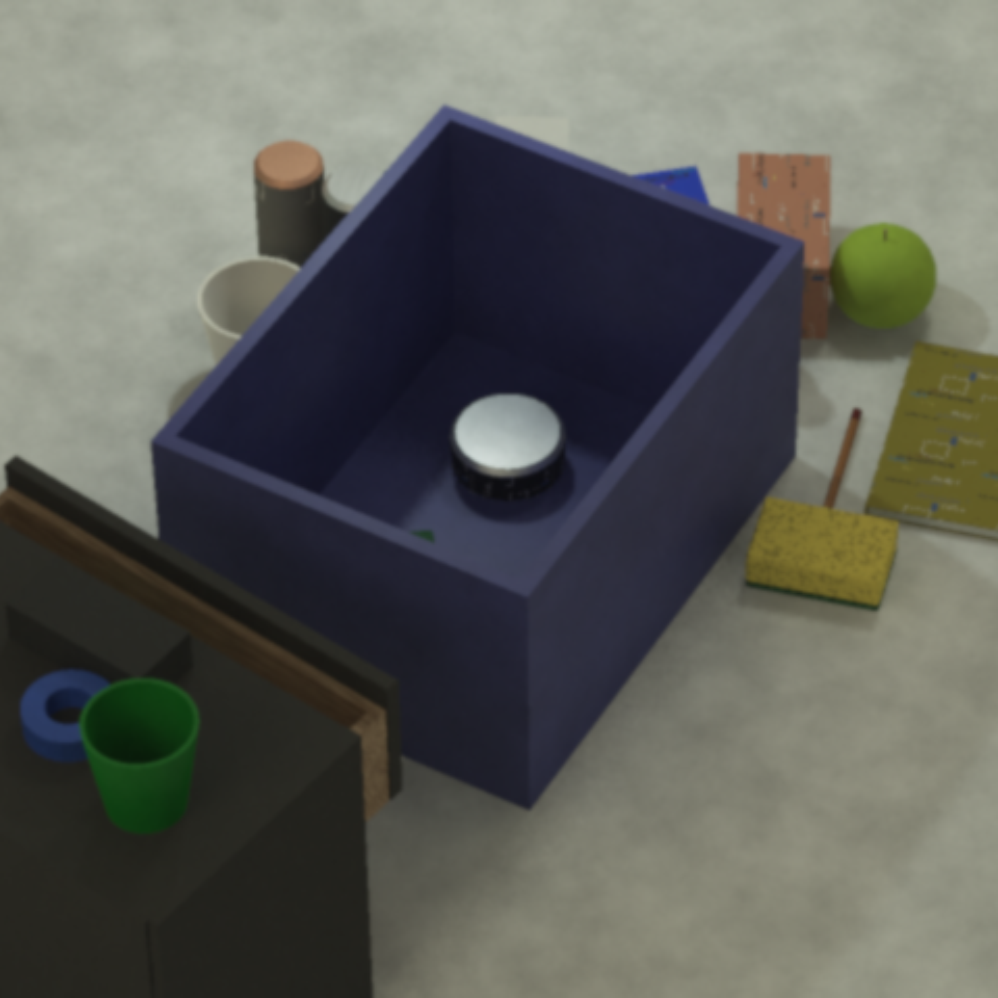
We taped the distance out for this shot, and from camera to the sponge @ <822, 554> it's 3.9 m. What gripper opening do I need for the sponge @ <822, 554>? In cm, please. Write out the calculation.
Distance = 390.0 cm (given)
Opposite edges: (813, 597), (829, 509)
Span in the image = sqrt((829 - 813)^2 + (597 - 509)^2) = 89 px
Focal length: about 5340 px
Actual span = distance * span in the image / focal length = 390.0 * 89 / 5340 = 6.5 cm
